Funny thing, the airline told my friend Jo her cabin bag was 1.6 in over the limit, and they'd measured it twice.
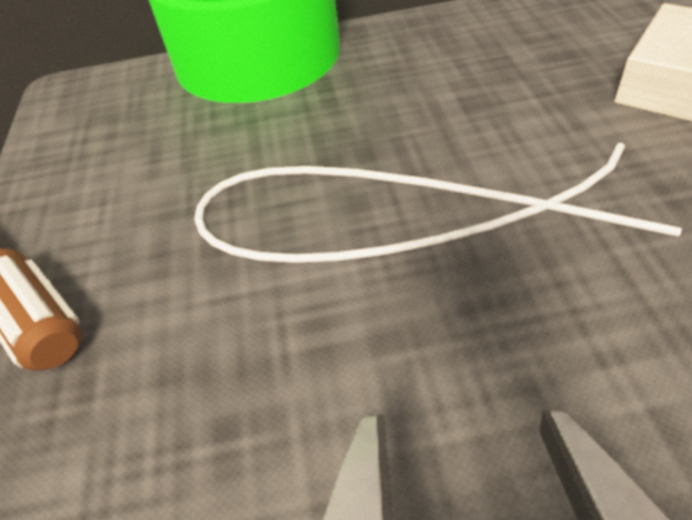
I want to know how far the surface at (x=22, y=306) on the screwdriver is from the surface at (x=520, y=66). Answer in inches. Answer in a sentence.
From the surface at (x=22, y=306) on the screwdriver to the surface at (x=520, y=66) it is 9.7 in.

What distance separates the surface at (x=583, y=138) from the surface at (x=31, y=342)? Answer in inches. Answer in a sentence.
The segment joining the surface at (x=583, y=138) and the surface at (x=31, y=342) has a length of 8.9 in.

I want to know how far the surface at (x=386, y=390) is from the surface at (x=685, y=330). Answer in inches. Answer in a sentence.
Going straight from the surface at (x=386, y=390) to the surface at (x=685, y=330) covers 3.8 in.

